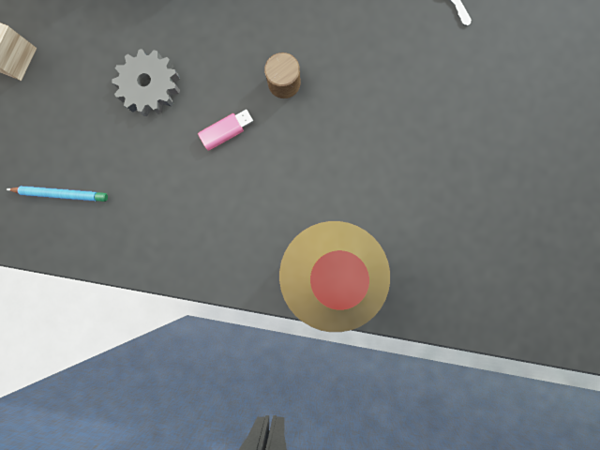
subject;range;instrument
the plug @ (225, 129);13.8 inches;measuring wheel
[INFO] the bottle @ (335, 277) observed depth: 7.7 inches
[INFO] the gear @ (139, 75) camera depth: 14 inches
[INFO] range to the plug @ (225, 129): 13.8 inches
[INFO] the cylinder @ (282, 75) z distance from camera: 13.2 inches
